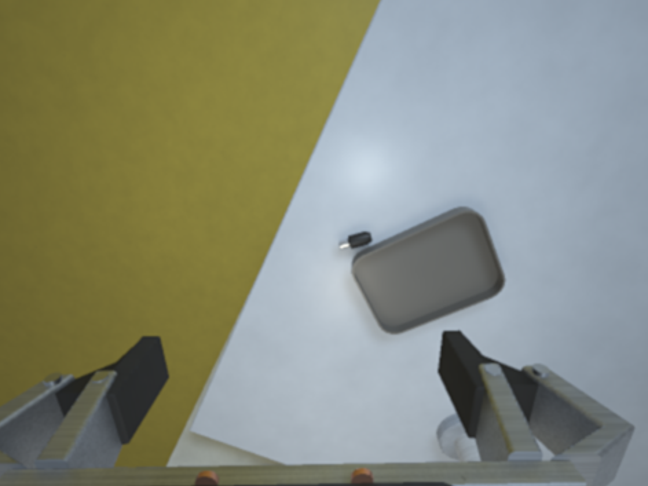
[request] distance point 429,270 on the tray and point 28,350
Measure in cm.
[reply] 202.1 centimeters
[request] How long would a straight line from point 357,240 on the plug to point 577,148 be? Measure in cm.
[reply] 27.2 centimeters
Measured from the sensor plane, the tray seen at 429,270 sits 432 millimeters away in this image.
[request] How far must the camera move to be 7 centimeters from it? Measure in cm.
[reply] 36.2 centimeters
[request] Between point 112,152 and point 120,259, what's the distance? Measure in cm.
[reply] 45 centimeters
